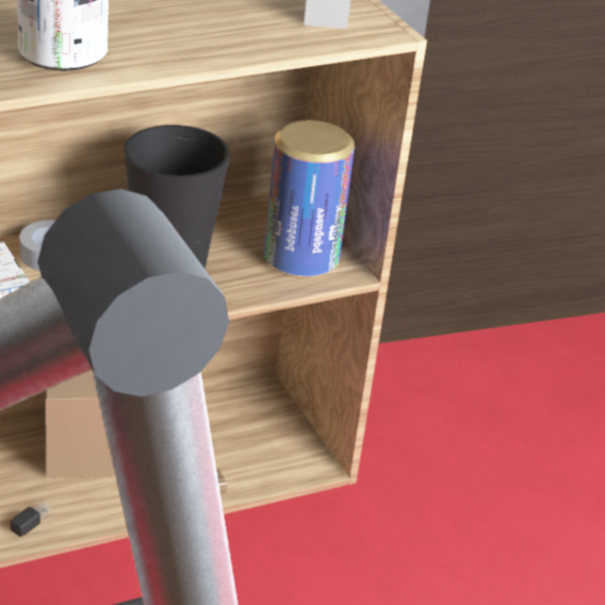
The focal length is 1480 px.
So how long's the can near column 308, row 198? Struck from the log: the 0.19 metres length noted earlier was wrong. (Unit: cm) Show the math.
Distance from the camera ≈ 125.2 cm
Edge pixels: (297, 277), (317, 122)
Apparent span = √((317 − 297)² + (277 − 122)²) = 156 px
Real span = distance from the camera × apparent span / focal length = 125.2 × 156 / 1480 = 13.2 cm
